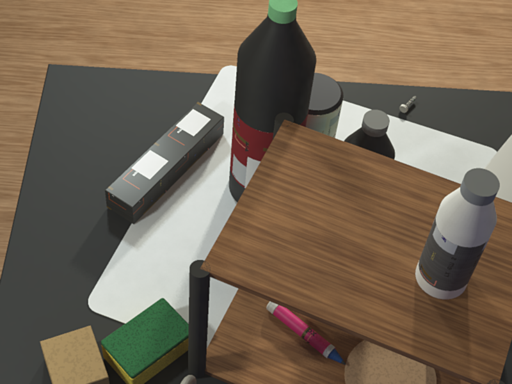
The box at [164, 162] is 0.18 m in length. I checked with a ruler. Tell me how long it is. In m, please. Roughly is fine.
0.18 m.
